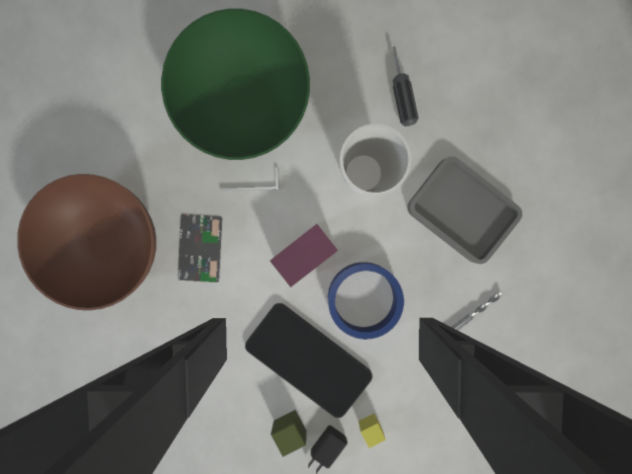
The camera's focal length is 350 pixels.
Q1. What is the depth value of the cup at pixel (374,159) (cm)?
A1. Approx. 43.7 cm.

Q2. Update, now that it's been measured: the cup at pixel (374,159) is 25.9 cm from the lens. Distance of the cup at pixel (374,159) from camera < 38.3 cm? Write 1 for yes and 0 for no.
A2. 1

